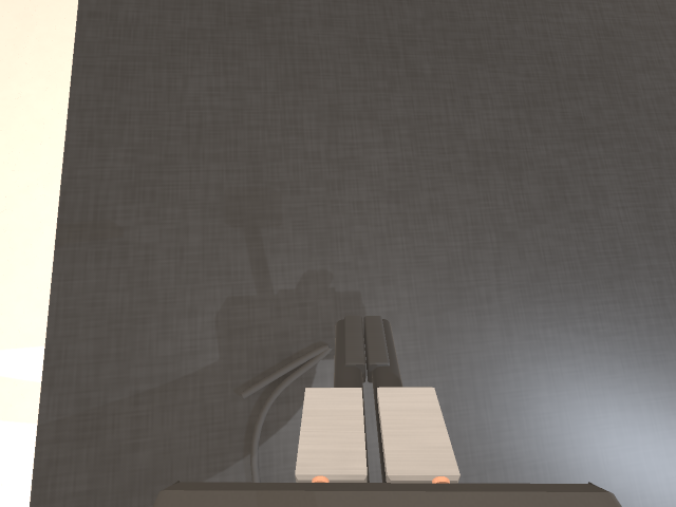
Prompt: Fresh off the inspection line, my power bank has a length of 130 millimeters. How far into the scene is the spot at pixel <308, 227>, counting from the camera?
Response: Approx. 327 millimeters

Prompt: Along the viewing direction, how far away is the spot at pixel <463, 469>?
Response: Approx. 296 millimeters

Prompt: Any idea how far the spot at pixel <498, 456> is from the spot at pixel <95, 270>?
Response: Approx. 420 millimeters

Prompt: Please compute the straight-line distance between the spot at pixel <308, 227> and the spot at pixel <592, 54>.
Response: Approx. 447 millimeters

